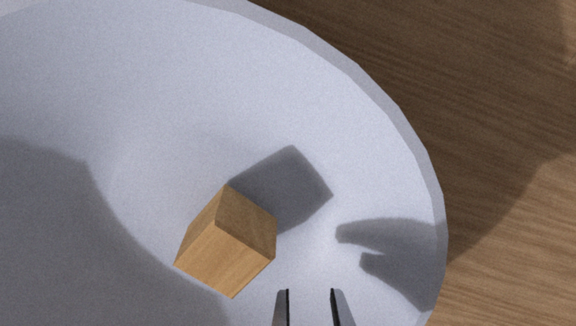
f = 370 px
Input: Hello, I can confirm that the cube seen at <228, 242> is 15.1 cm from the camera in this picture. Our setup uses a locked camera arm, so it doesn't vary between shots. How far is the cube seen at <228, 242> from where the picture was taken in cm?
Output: 15.1 cm.
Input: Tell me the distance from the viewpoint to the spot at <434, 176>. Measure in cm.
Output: 12 cm.
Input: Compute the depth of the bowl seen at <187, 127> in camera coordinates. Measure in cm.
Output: 16.2 cm.
